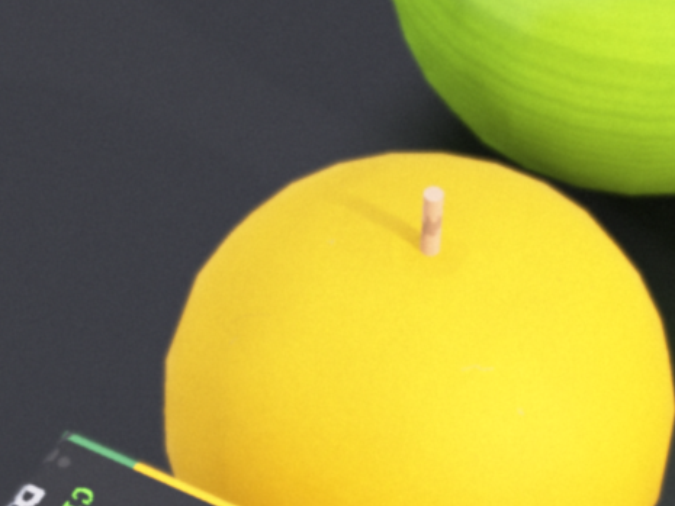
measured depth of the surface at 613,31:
38.1 cm.
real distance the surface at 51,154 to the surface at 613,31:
10.2 cm.
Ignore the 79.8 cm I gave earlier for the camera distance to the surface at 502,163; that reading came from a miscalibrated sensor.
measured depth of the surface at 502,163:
43.4 cm.
